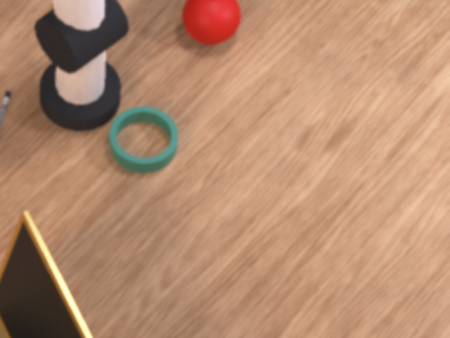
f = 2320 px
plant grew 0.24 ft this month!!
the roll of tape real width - 0.3 ft
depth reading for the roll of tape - 10.3 ft
